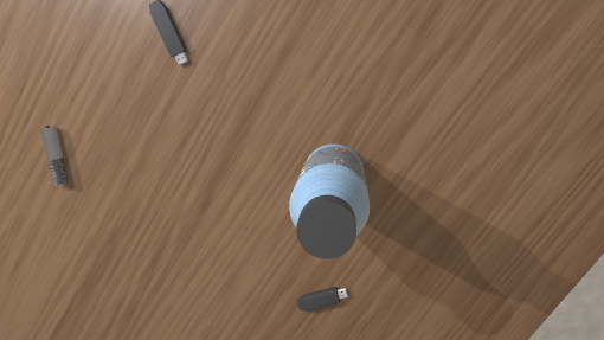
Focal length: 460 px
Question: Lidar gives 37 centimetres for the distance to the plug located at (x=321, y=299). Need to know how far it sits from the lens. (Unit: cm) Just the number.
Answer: 37

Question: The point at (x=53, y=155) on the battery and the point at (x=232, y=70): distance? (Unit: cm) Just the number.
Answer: 15.1

